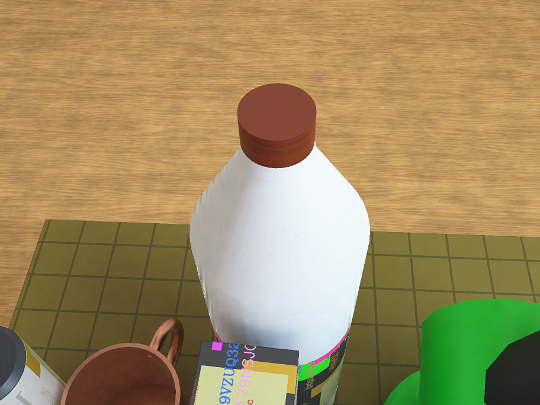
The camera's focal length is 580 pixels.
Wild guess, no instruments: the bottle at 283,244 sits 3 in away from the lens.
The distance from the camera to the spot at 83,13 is 76 in.
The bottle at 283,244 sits 9 in from the camera.
